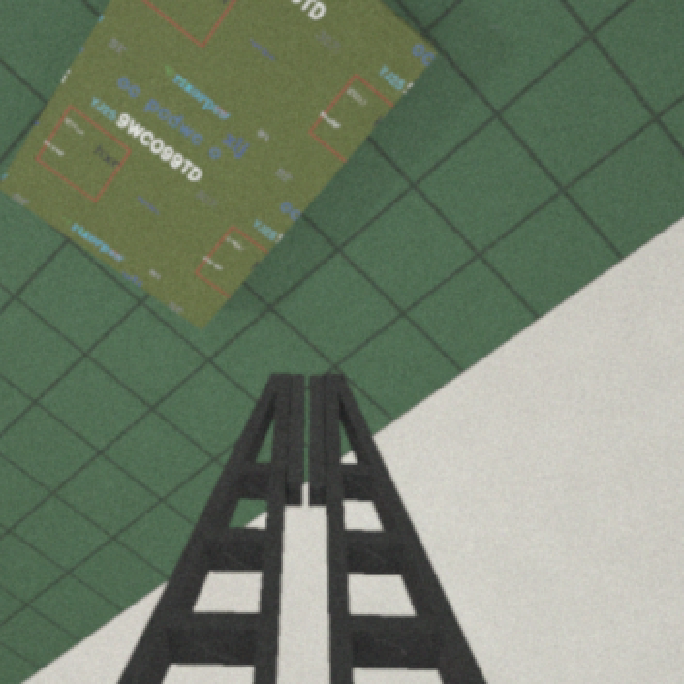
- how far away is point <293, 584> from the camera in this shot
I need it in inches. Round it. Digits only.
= 74
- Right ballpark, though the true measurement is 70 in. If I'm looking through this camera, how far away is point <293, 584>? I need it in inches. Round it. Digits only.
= 70
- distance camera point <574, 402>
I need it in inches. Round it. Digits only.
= 58
